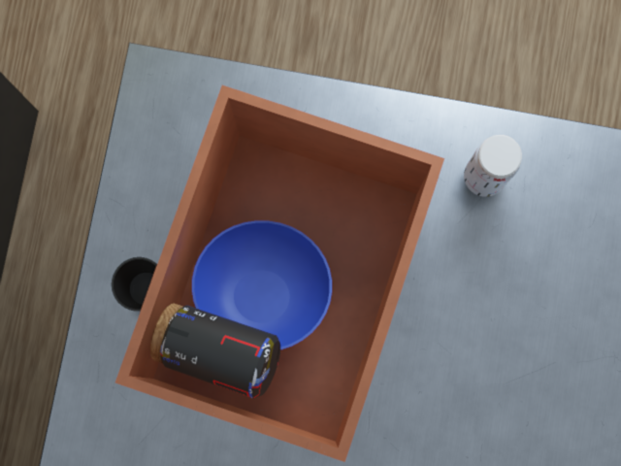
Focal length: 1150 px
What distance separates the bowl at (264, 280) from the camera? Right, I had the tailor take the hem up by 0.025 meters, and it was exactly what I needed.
roughly 1.59 meters
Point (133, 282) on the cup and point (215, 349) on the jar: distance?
roughly 0.28 meters
